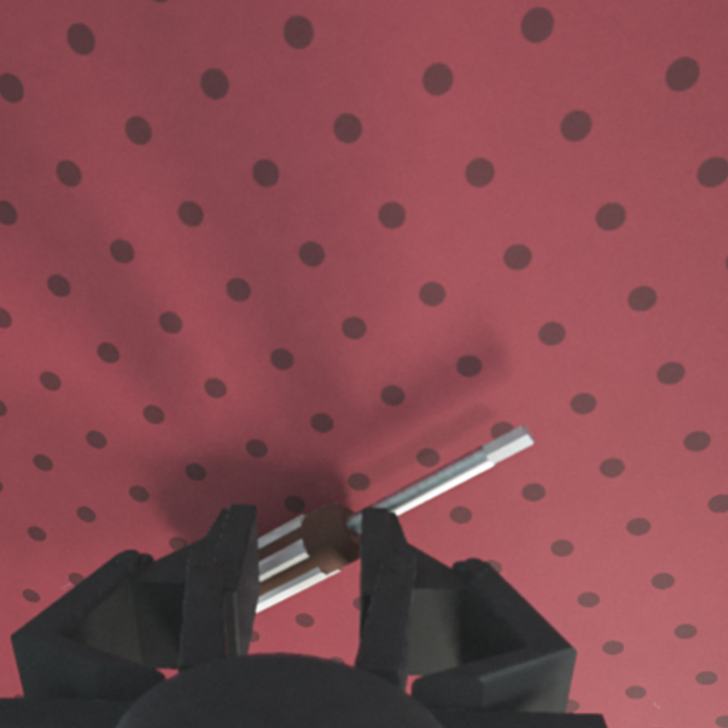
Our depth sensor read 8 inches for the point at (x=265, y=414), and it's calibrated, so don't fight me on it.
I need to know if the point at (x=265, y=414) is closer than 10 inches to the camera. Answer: yes
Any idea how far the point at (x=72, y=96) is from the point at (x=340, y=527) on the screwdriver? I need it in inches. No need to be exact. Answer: about 5 inches
